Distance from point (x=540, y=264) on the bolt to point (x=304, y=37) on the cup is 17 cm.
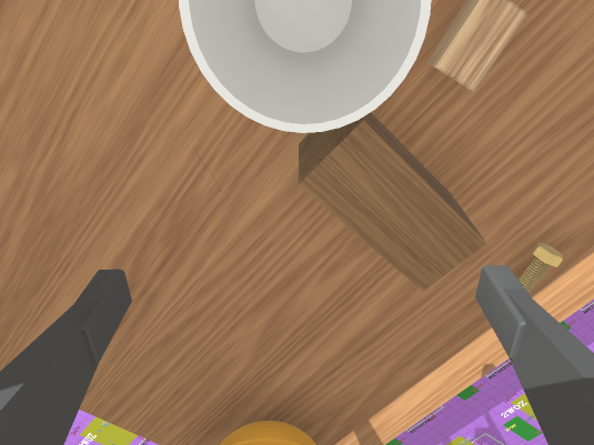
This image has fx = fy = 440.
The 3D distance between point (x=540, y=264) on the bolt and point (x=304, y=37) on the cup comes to 17 cm.
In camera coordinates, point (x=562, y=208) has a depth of 23 cm.
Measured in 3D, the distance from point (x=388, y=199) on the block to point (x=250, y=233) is 9 cm.
